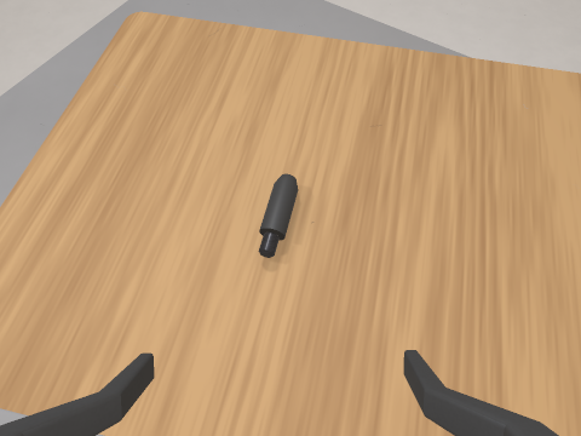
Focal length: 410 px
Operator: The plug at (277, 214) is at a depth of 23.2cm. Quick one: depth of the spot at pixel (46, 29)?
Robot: about 136.5cm
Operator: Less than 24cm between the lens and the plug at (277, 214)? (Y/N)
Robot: Y
